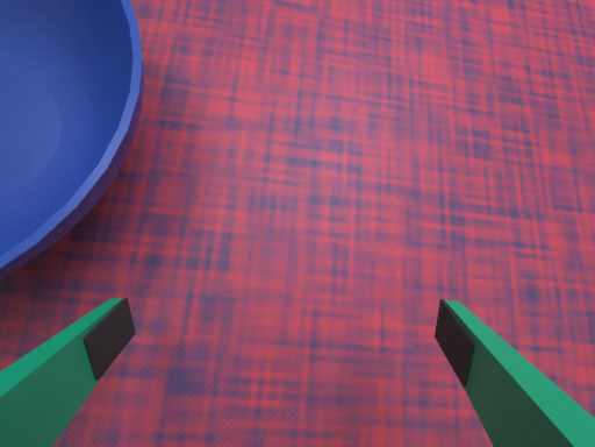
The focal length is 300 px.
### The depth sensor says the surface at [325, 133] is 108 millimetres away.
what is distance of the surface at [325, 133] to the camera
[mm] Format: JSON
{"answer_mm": 108}

